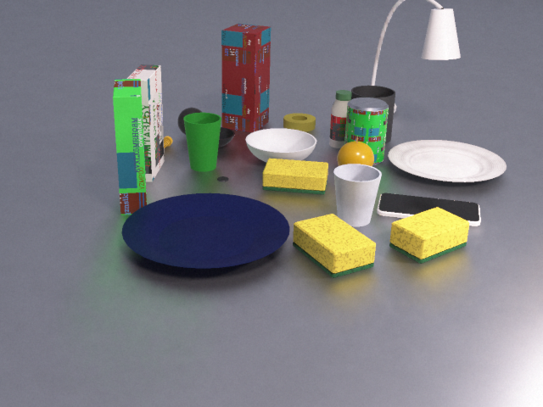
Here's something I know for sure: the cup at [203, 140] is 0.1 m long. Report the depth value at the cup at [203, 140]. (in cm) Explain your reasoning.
True span = 10.0 cm (your figure)
Endpoints: (202, 113), (202, 170)
Apparent span = 170 − 113 = 57 px
Focal length ≈ 740 px
Distance = focal length × true span ÷ apparent span = 740 × 10.0 ÷ 57 = 129.8 cm
